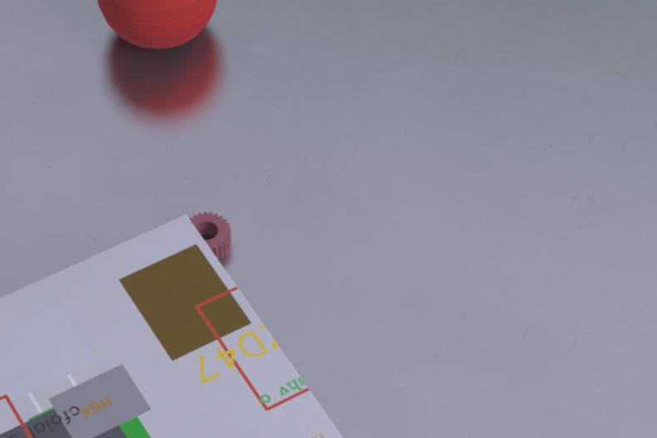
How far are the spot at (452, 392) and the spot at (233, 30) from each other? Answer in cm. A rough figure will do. The distance is about 26 centimetres.
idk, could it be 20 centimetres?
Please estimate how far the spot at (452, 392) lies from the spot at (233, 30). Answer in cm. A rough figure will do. It comes to 26 centimetres.
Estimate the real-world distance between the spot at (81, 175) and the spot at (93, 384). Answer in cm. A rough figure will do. roughly 18 centimetres
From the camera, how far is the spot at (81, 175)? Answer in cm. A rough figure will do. Estimated at 102 centimetres.
